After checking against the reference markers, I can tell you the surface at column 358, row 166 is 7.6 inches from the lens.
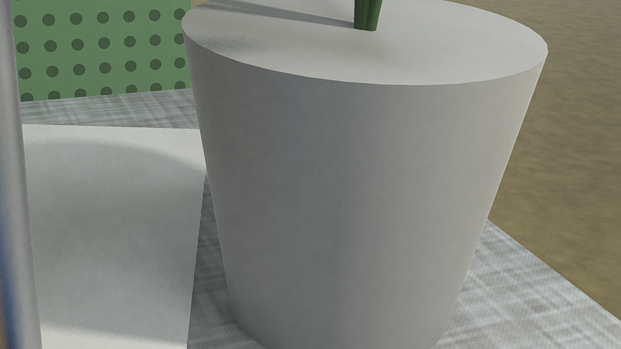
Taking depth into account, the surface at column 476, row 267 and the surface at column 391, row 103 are 4.7 inches apart.
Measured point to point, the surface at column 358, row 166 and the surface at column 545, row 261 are 64.3 inches apart.
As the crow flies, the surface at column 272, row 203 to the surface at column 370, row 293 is 1.4 inches.
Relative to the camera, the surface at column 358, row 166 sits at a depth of 7.6 inches.
